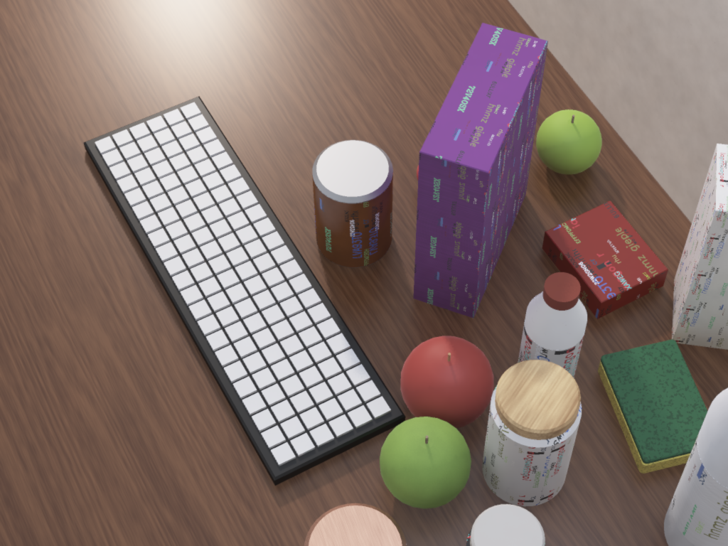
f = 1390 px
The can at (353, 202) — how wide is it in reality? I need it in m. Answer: 0.071
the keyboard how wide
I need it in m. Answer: 0.13
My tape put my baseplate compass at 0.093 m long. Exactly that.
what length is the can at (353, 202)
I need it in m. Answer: 0.125
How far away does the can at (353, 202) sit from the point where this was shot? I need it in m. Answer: 1.247
